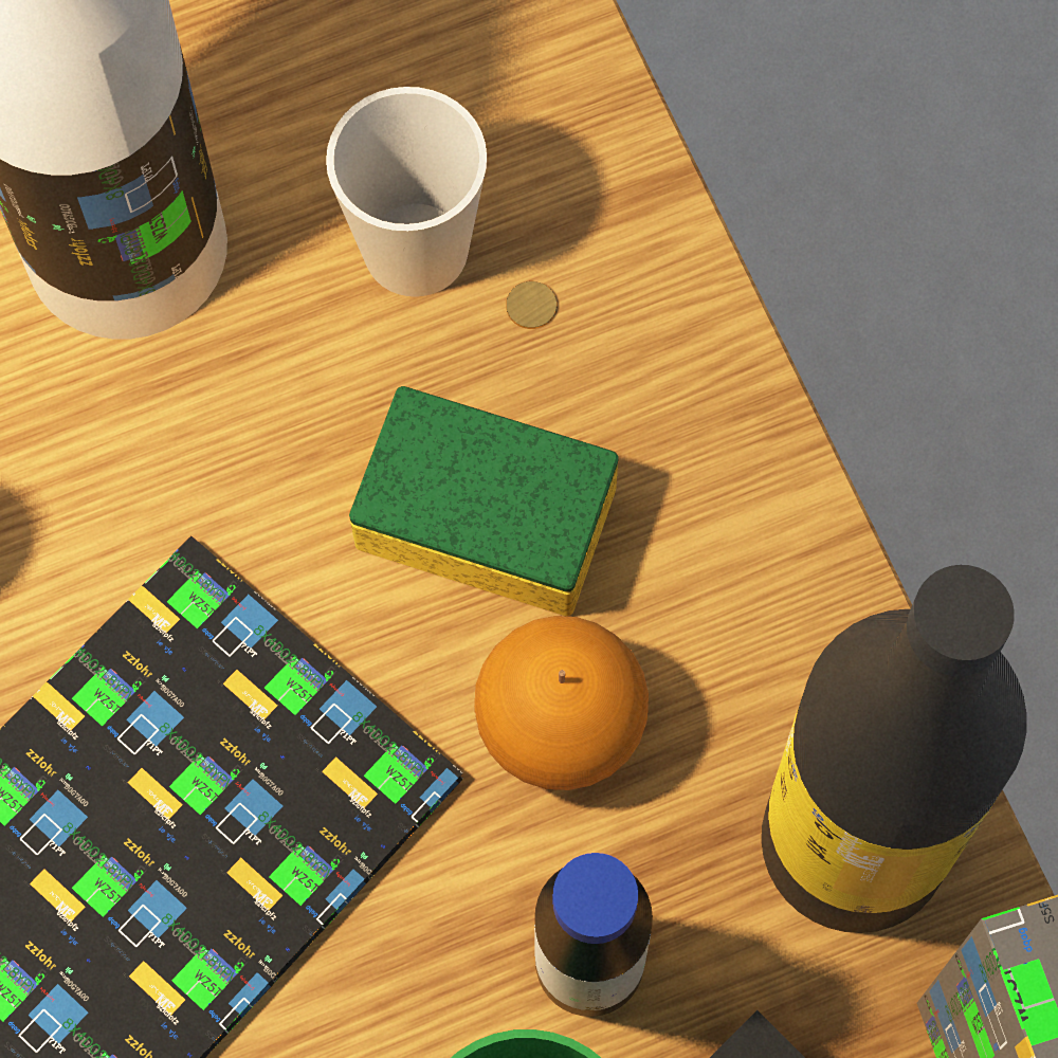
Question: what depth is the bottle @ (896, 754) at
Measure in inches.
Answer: 34.8 inches

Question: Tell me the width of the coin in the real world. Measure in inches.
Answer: 0.8 inches

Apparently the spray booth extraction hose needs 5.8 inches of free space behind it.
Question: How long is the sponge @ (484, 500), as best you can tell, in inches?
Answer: 3.9 inches

